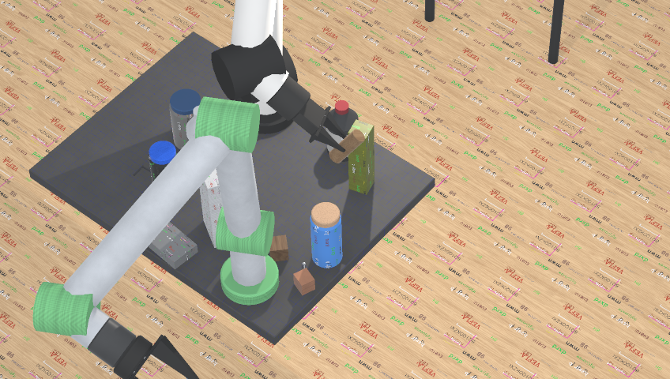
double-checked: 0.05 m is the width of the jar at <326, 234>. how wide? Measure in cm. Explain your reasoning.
True size = 5.0 cm (as stated)
No estimate is needed, so the answer is 5.0 cm.
